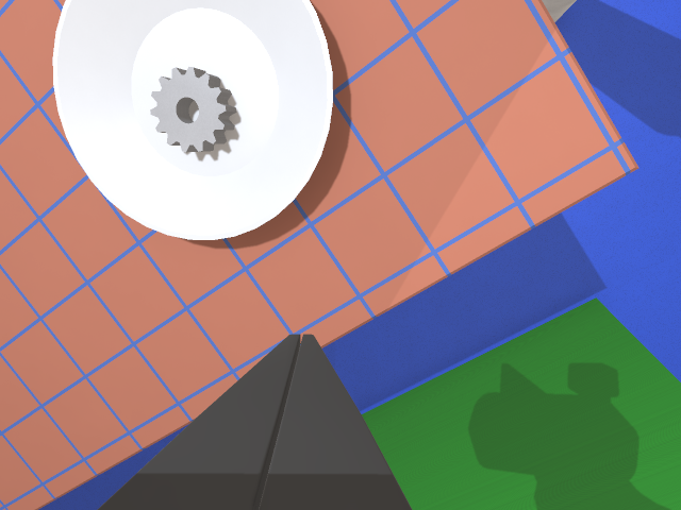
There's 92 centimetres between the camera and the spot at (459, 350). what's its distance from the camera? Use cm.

92

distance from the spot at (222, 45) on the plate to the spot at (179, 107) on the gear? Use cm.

4.4

